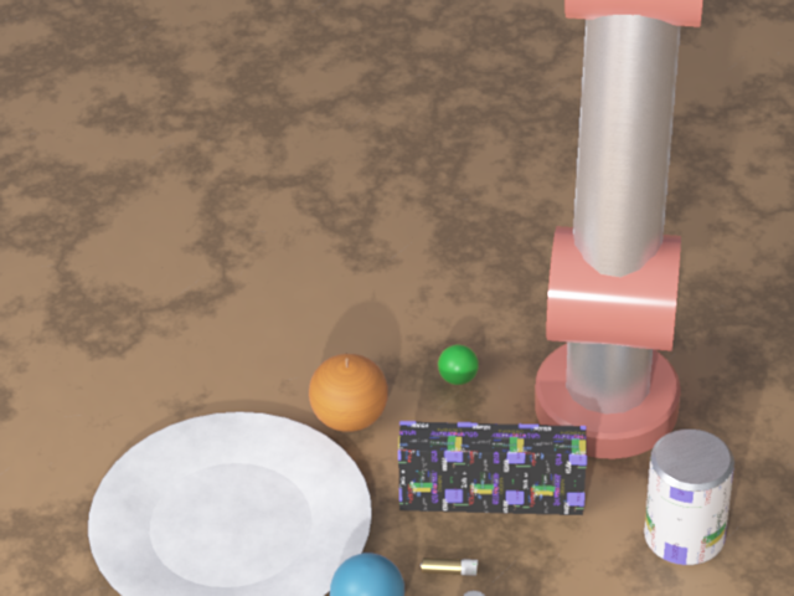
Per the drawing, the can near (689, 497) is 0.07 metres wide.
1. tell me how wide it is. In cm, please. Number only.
7
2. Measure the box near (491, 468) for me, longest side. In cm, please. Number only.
17
